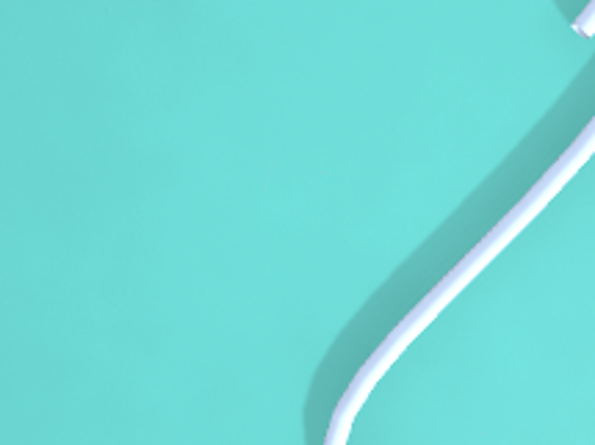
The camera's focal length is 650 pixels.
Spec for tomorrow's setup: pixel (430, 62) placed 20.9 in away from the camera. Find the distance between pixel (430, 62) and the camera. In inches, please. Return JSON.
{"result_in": 7.1}
